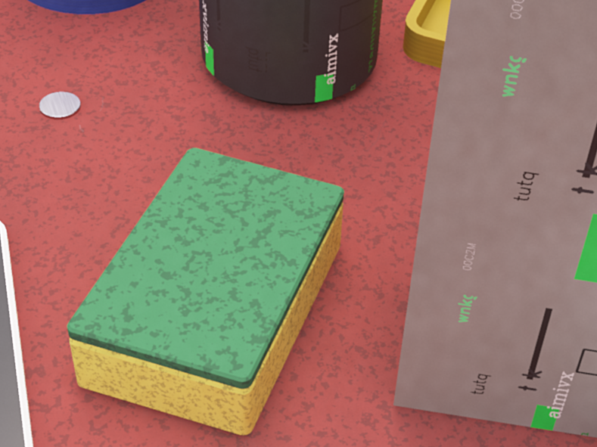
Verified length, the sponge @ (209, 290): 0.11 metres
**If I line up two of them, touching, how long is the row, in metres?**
0.22

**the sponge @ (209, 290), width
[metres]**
0.07

